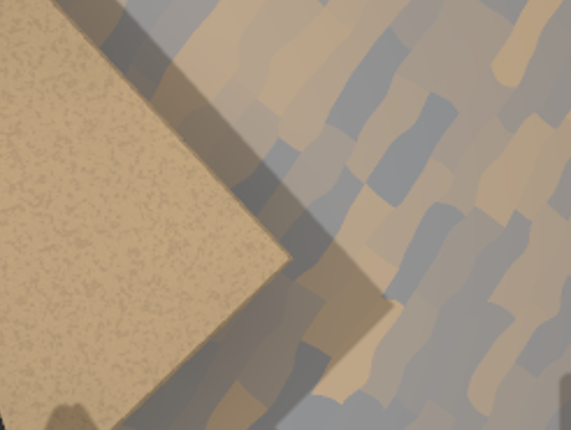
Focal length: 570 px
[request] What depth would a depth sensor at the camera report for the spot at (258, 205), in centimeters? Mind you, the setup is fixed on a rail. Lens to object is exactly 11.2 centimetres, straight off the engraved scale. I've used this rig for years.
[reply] 11.2 centimetres
